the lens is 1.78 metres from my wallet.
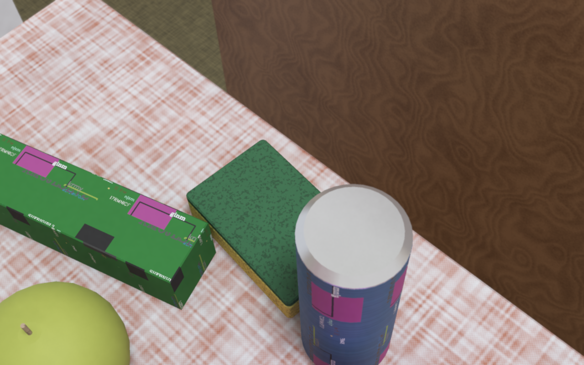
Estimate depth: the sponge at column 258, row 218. 0.46 metres
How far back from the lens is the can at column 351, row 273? 0.32 metres
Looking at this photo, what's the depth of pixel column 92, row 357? 0.37 metres
